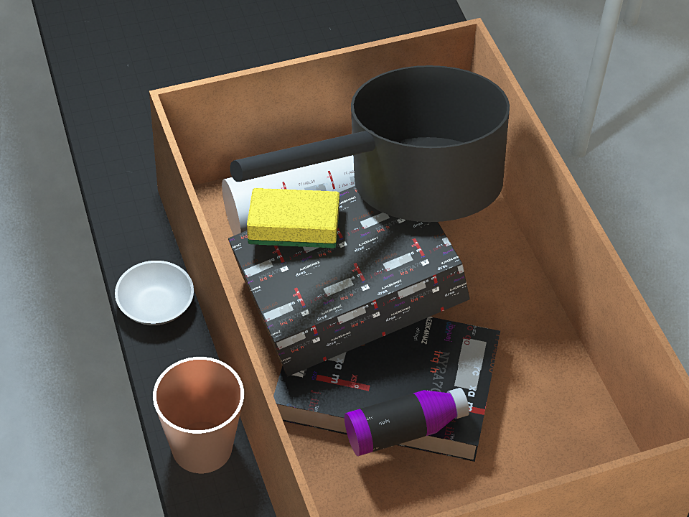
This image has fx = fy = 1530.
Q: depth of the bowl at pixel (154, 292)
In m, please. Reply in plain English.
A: Its depth is about 1.74 metres.
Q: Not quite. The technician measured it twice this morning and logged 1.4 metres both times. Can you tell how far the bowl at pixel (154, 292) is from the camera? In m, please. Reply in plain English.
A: I'll go with the given 1.4 metres.
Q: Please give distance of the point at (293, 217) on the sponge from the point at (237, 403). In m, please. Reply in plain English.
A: 0.17 metres
